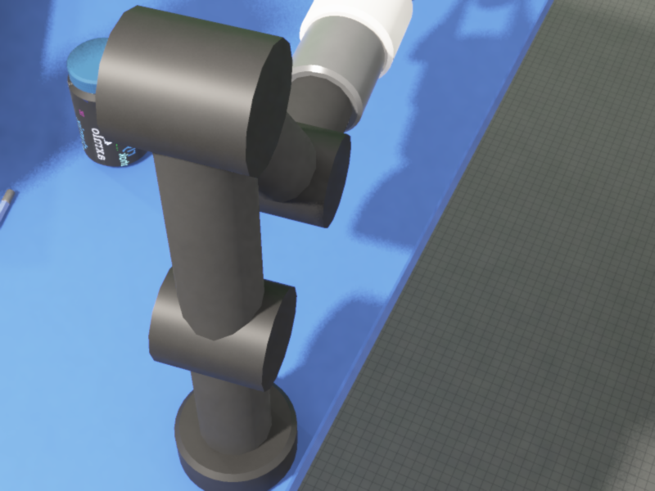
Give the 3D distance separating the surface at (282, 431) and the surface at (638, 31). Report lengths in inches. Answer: 65.5
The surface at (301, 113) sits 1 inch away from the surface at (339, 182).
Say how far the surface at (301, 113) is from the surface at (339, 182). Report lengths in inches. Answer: 1
